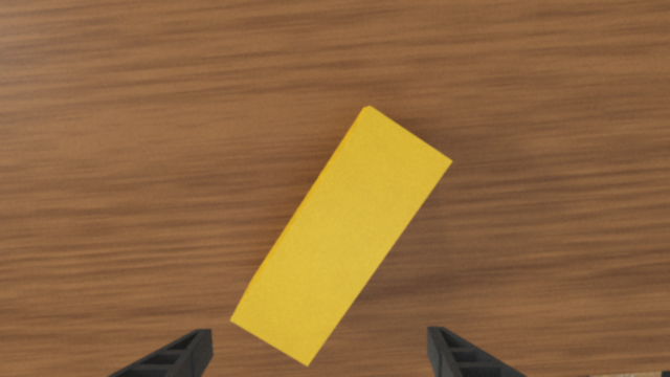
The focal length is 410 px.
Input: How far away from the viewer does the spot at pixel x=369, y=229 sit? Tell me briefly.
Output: Close to 0.261m.
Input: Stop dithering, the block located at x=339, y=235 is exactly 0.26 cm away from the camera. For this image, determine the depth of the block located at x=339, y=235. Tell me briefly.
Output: 0.26 cm can't be right. It looks like about 0.262m.
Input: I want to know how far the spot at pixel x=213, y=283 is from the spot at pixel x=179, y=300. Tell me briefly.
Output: Somewhere around 0.033m.
